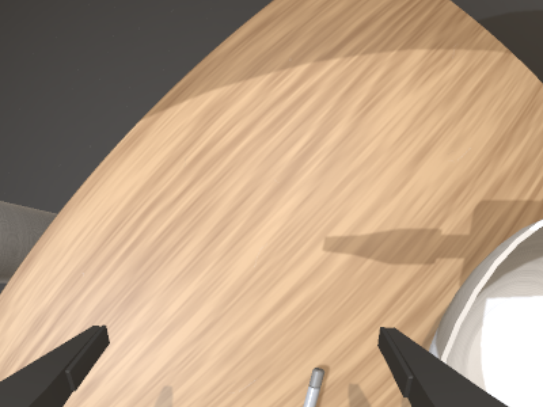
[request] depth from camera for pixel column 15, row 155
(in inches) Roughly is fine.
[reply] about 42 in
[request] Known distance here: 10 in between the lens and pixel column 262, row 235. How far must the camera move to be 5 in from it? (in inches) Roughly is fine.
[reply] 5 in
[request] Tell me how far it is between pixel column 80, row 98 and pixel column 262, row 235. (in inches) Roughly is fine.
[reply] about 46 in
